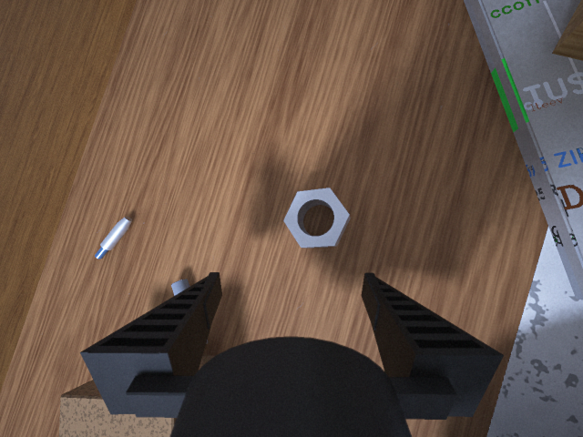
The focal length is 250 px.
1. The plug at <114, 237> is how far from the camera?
Approximately 18.5 cm.
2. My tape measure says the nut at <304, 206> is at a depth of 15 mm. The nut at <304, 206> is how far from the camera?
Roughly 14.6 cm. The 15 mm figure must have the wrong number or unit.
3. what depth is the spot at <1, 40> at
The spot at <1, 40> sits about 150.9 cm away.
